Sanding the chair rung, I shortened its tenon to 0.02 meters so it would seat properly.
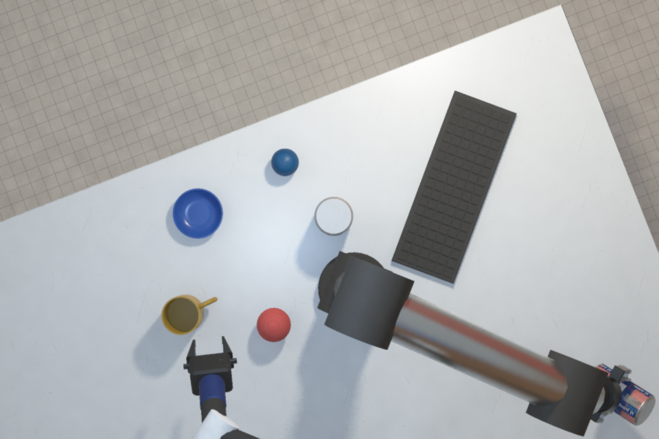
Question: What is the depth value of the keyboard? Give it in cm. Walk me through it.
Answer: Physical size ≈ 12.9 cm
Endpoints: (422, 175), (484, 198)
Size in the image = √((484 − 422)² + (198 − 175)²) = 66 px
Focal length ≈ 1320 px
Depth = focal length × physical size ÷ size in the image = 1320 × 12.9 ÷ 66 = 258.0 cm
